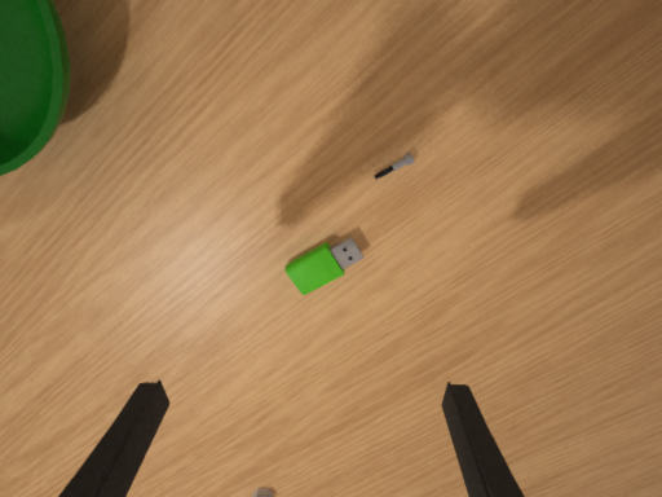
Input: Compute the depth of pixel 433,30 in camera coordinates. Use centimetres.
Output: Roughly 12.1 centimetres
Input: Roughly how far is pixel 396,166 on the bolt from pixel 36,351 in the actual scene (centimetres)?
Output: Roughly 21.9 centimetres
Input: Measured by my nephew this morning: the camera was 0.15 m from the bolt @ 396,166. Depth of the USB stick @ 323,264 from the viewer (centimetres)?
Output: Roughly 16.5 centimetres
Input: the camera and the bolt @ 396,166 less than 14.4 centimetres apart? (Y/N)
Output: N
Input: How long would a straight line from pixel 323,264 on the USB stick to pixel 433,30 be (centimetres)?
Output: Roughly 11.2 centimetres
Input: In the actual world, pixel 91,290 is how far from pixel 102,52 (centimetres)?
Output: Roughly 12.2 centimetres
